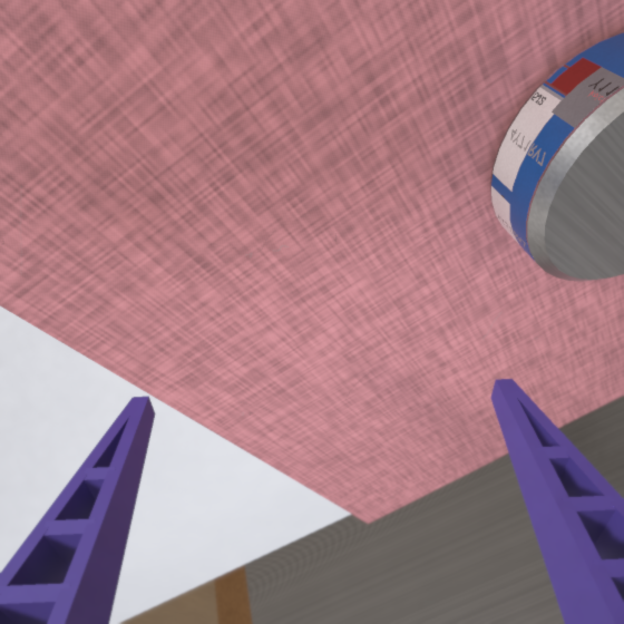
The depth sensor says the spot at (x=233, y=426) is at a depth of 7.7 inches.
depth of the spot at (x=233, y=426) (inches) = 7.7
